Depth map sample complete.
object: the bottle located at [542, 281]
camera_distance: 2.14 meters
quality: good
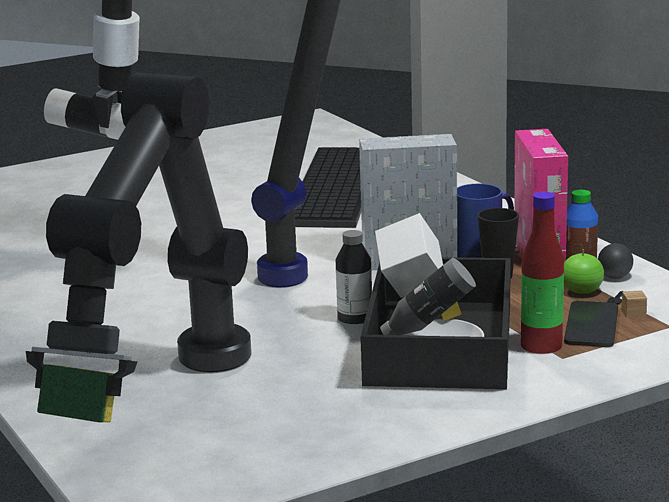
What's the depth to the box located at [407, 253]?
2.2 meters
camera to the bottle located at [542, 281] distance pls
2.14 meters
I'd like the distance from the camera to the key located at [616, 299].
2.35 meters
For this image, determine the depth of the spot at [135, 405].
2.07 meters
